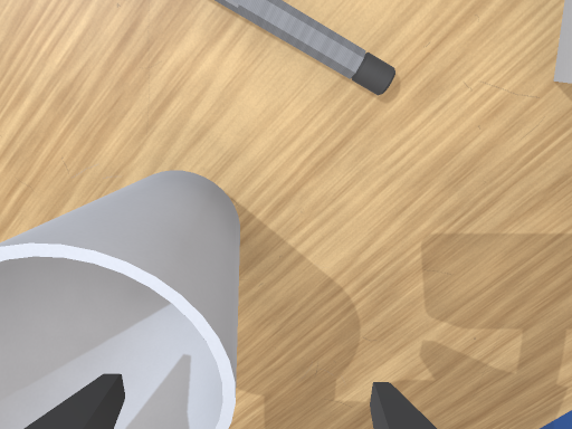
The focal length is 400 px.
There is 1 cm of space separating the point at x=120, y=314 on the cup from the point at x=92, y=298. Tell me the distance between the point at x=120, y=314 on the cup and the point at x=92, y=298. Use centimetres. It comes to 1 cm.
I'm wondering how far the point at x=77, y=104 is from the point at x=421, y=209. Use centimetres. 12 cm
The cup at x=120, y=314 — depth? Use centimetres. It's 12.6 cm away.
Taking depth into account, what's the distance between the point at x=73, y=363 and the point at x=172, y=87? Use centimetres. I get 8.5 cm.
